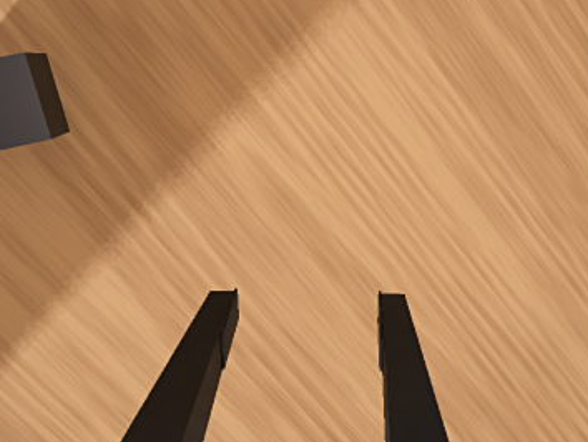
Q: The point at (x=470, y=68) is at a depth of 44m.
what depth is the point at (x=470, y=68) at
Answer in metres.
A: I think there's been a mix-up: it looks like 0.27m, not 44m.
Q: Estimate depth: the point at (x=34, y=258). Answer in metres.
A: 0.28m
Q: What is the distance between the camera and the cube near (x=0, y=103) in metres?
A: 0.24m
